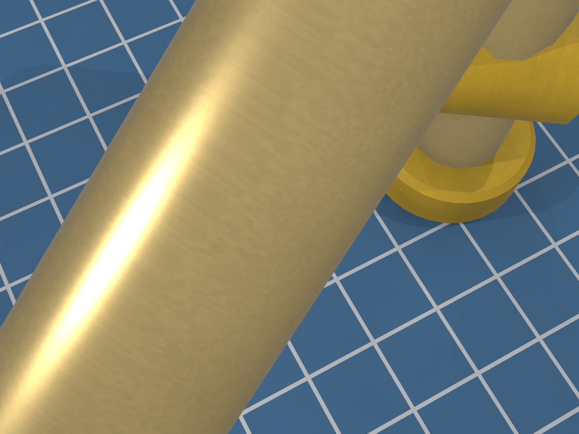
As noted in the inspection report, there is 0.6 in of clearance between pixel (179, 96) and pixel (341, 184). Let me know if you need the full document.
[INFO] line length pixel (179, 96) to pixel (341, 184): 0.6 in.
